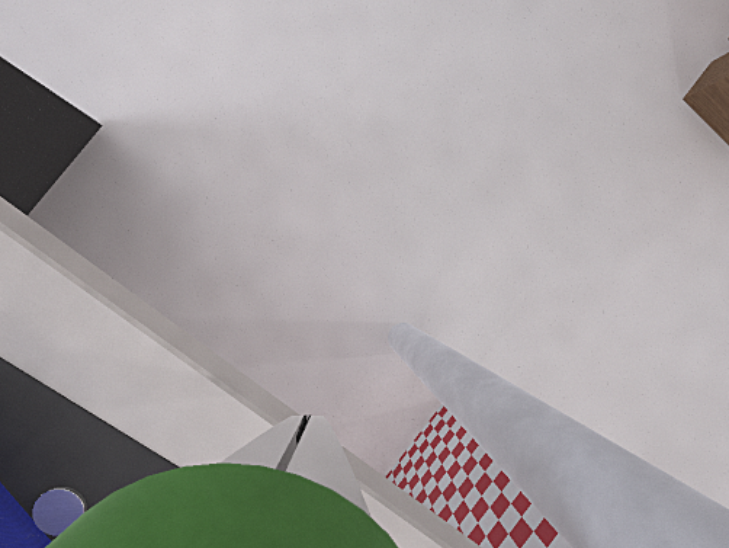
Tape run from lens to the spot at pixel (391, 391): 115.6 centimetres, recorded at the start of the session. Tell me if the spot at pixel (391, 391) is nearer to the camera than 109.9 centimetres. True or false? False
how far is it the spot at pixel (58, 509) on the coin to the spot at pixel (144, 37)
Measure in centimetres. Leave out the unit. 129.7
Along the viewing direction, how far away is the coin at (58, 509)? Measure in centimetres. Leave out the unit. 16.5
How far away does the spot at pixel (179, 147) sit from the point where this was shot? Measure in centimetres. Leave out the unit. 109.7
